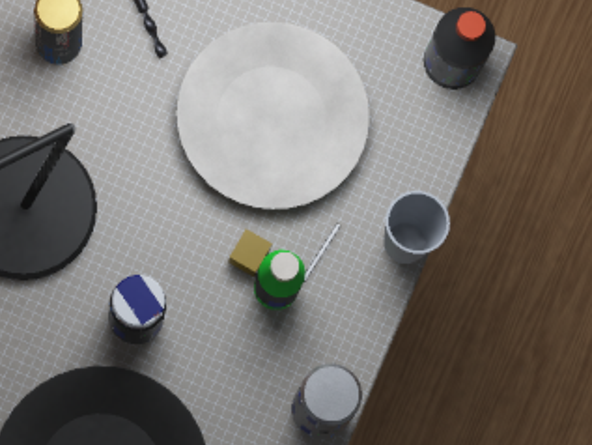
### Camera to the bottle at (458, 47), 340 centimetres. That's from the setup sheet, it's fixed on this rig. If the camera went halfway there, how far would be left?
170 centimetres

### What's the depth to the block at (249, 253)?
343 centimetres

